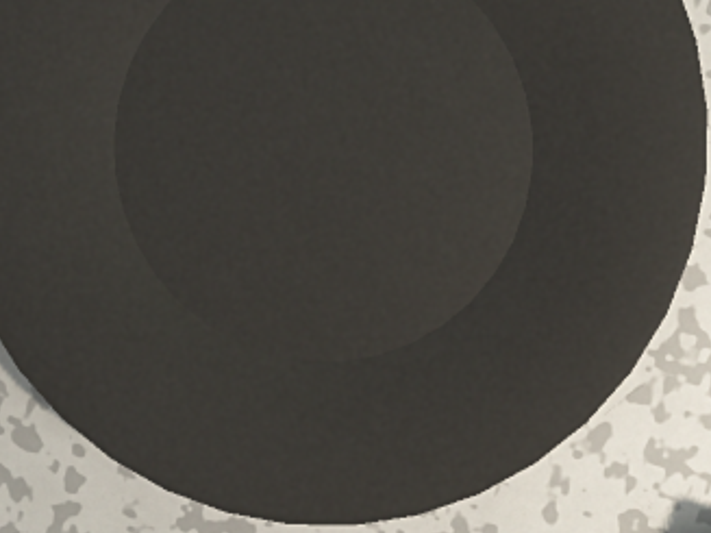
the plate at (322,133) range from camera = 267 millimetres
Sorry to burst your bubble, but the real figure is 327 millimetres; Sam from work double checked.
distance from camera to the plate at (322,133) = 327 millimetres
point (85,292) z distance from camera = 339 millimetres
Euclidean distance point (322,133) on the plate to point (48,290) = 126 millimetres
